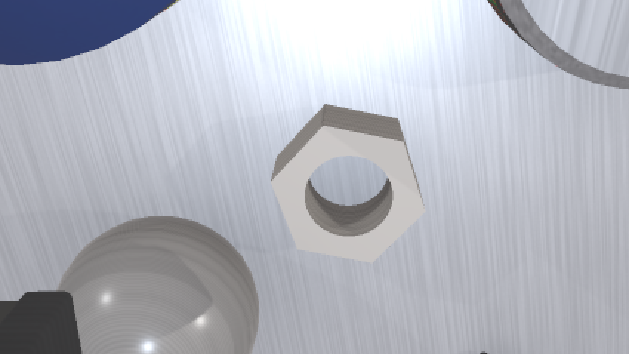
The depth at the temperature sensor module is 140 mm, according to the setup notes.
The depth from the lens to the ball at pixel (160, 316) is 175 mm.
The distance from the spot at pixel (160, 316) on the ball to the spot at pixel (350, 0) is 98 mm.
